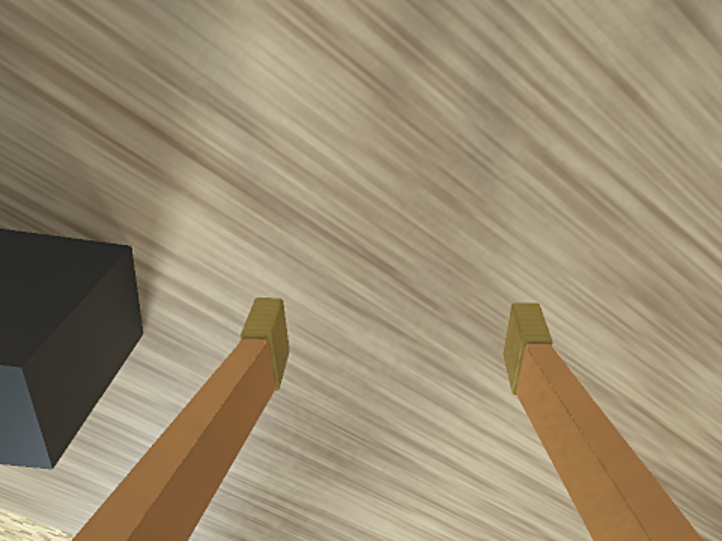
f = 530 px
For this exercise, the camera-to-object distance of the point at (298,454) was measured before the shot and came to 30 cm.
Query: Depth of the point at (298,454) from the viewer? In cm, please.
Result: 30 cm
